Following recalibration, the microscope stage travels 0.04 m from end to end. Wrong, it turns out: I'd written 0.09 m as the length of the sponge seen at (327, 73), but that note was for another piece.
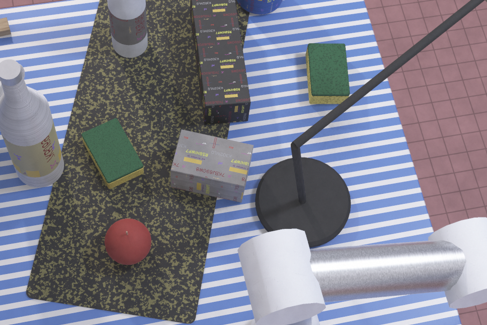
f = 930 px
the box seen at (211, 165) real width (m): 0.12
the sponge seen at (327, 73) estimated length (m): 0.11
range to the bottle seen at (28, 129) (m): 1.3
